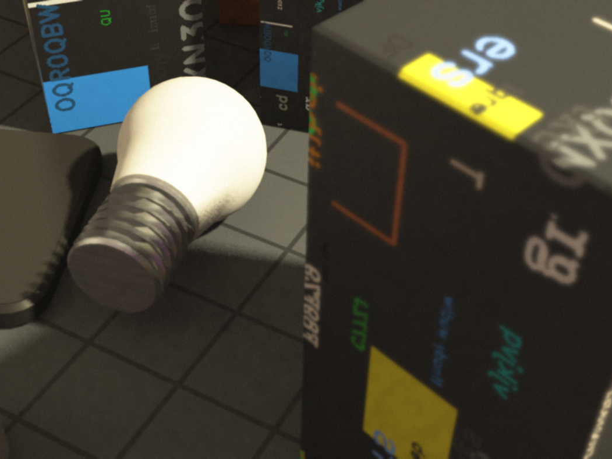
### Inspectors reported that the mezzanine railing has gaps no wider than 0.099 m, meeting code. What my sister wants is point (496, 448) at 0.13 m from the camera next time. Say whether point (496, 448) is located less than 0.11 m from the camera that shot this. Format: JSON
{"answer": false}

